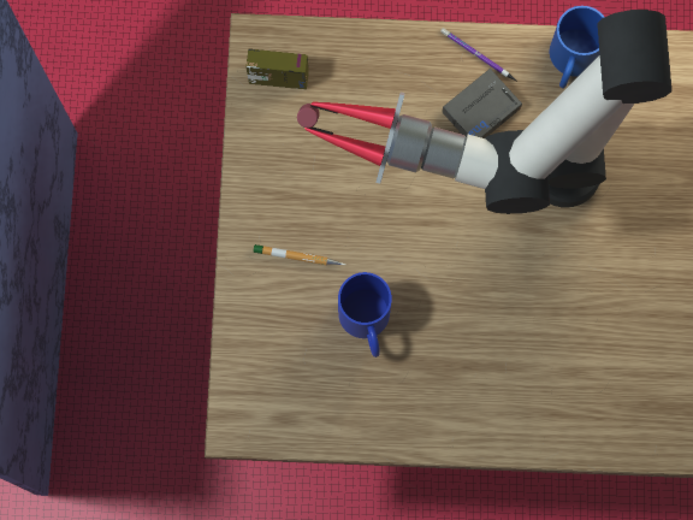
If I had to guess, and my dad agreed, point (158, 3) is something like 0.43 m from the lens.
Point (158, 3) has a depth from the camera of 3.09 m.
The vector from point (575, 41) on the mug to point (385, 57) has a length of 0.28 m.
